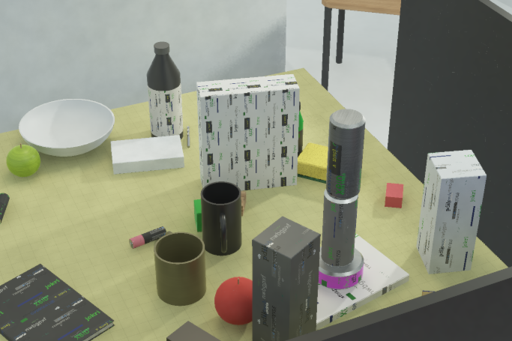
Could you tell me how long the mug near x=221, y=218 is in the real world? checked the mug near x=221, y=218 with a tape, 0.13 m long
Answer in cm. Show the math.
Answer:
Actual span ≈ 13.0 cm (your figure)
So the length is 13.0 cm.
